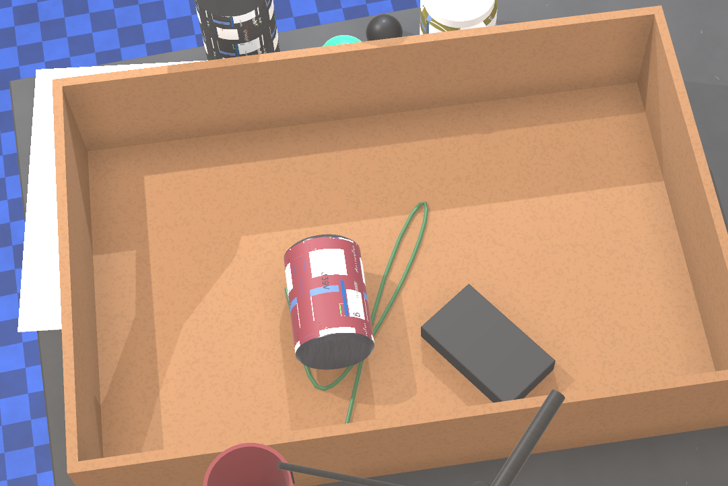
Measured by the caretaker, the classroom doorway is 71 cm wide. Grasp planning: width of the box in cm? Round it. 7 cm
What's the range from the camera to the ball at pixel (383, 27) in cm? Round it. 146 cm
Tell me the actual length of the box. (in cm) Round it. 12 cm
